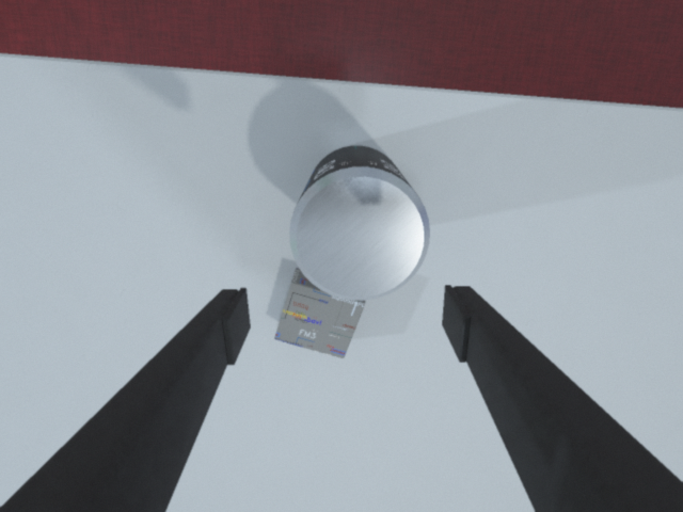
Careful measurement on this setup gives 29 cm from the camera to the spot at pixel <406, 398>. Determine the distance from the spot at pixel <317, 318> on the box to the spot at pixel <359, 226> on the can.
About 10.3 cm
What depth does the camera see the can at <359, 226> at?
About 15.4 cm
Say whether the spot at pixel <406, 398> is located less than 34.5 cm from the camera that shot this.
Yes
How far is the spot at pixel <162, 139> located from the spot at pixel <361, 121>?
About 11.4 cm
